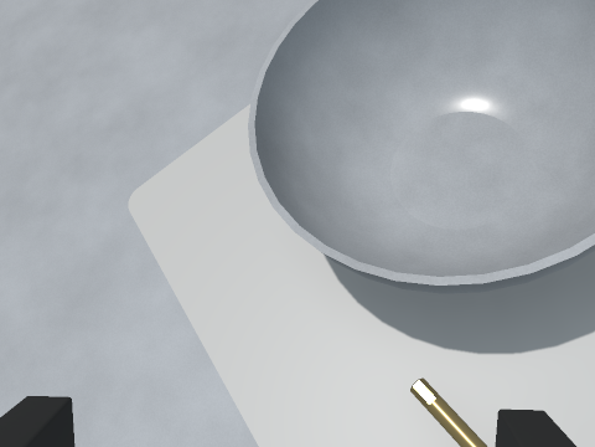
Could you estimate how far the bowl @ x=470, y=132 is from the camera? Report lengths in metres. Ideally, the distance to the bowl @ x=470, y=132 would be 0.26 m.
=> 0.27 m.
